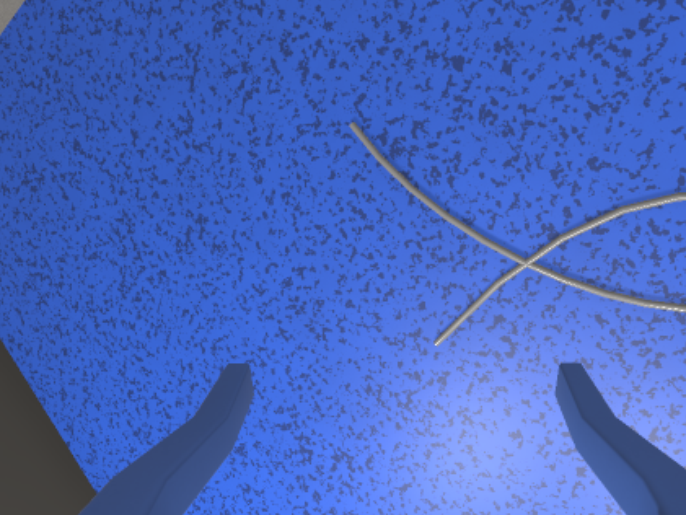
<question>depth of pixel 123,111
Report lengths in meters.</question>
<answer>approximately 0.555 m</answer>
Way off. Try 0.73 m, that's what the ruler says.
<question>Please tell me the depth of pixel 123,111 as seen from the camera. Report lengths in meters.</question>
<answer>0.73 m</answer>
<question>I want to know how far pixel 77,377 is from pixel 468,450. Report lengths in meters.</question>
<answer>approximately 0.629 m</answer>
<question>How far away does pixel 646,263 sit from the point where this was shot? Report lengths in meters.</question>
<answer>approximately 0.479 m</answer>
